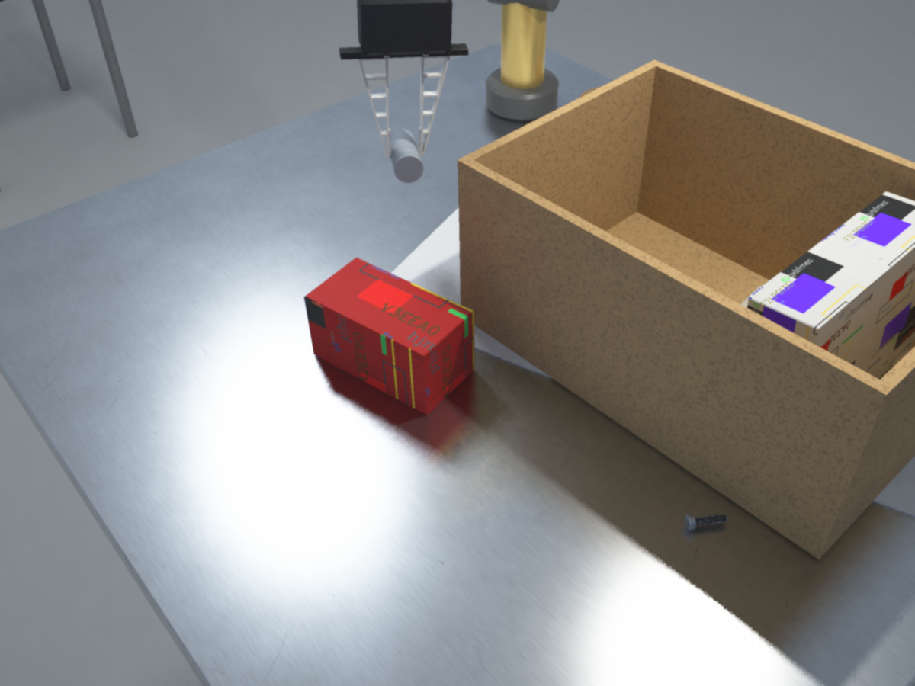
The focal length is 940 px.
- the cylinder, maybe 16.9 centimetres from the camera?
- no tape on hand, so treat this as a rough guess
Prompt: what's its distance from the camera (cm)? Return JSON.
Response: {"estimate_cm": 85.9}

